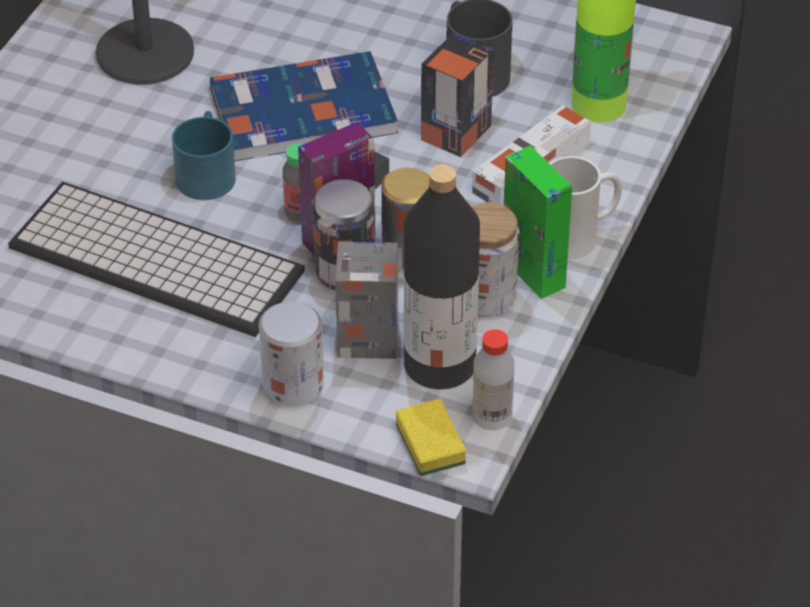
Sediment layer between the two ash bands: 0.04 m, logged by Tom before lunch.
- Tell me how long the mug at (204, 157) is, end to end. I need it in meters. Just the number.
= 0.11
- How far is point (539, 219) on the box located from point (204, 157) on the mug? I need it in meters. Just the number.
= 0.46
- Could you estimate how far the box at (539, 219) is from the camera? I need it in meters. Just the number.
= 2.87
